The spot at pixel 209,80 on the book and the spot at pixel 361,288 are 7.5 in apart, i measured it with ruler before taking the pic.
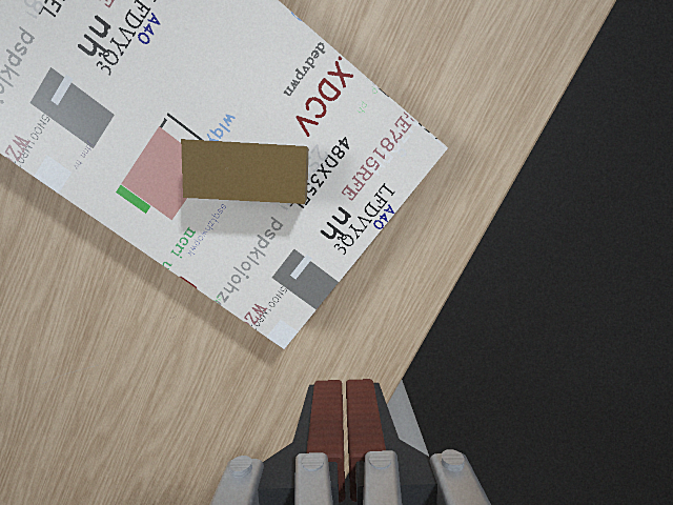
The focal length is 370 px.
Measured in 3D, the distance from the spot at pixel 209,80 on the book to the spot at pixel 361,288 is 7.5 in.
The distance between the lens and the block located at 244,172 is 8.8 in.
